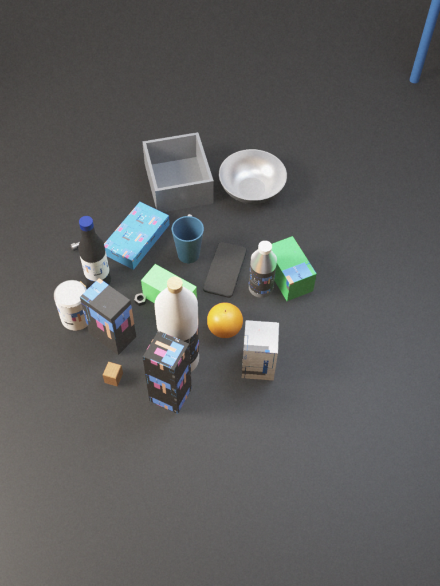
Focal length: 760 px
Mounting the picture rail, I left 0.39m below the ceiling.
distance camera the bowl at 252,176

2.05m.

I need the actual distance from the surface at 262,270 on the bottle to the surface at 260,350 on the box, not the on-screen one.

0.22m.

